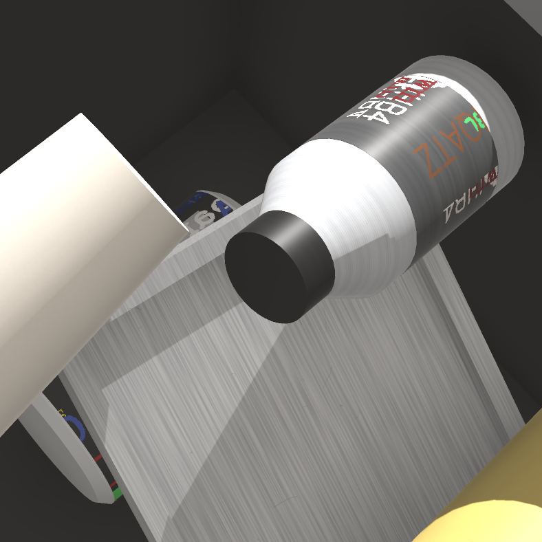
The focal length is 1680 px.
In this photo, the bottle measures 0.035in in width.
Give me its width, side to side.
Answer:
Roughly 1.9in. The 0.035in figure must have the wrong number or unit.
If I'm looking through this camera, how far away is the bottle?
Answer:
About 18.7in.
